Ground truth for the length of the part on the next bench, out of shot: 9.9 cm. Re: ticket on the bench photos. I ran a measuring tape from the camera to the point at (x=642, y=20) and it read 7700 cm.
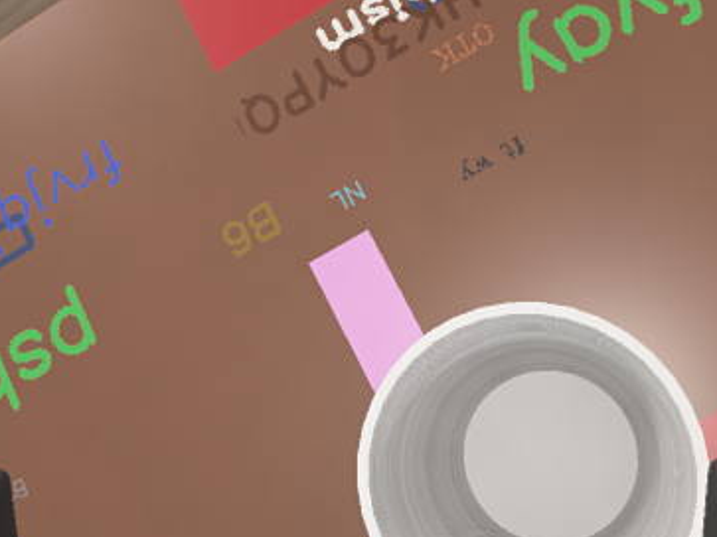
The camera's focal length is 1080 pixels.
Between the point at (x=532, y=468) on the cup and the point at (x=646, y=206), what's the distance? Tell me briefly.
About 9.8 cm.
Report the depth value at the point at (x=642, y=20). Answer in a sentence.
Roughly 38 cm. The 7700 cm figure must have the wrong number or unit.
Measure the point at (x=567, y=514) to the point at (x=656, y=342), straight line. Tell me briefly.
6.5 cm
